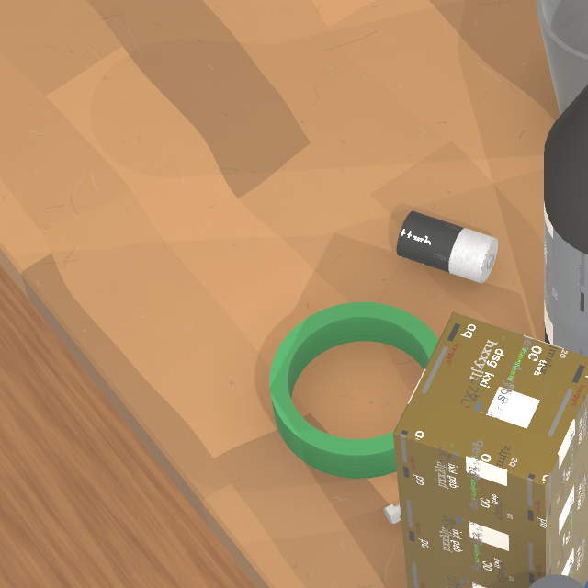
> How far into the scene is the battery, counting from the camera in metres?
1.53 m.
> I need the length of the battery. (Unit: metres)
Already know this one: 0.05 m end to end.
0.05 m.
